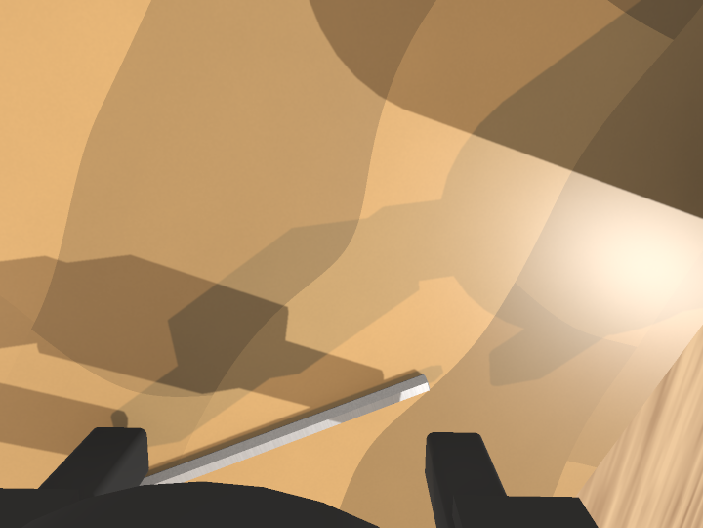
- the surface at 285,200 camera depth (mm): 137
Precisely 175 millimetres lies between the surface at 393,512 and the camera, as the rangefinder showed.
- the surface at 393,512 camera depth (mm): 175
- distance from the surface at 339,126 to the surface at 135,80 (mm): 47
